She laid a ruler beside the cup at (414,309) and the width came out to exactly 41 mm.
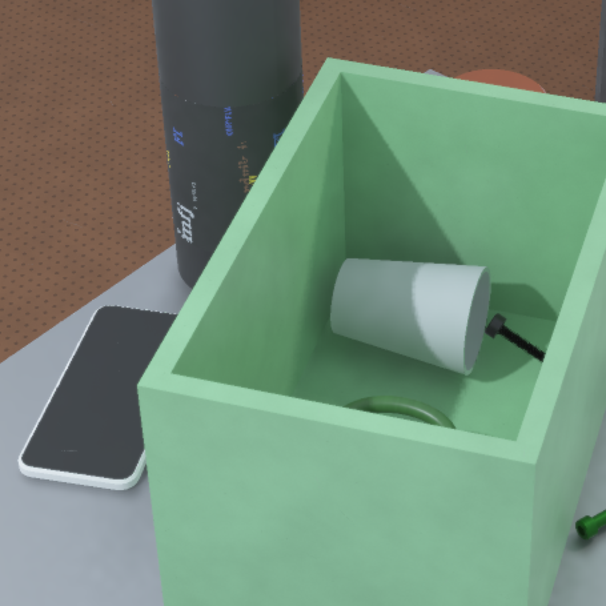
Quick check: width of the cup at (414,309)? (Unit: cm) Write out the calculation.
Real size ≈ 4.1 cm (as stated)
There's nothing to calculate: the width is 4.1 cm.
